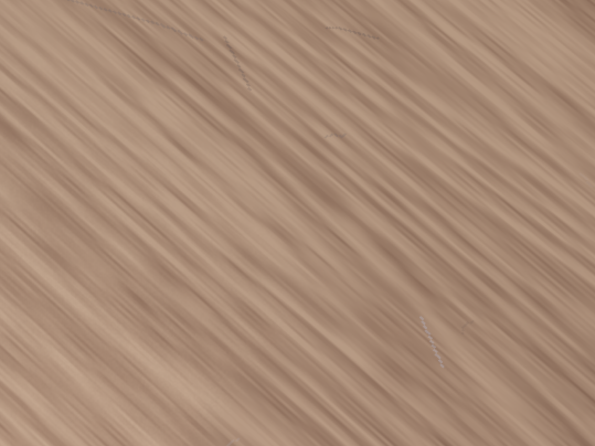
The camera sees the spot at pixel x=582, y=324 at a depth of 59.3 centimetres.
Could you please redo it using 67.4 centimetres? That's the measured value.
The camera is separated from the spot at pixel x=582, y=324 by 67.4 centimetres.
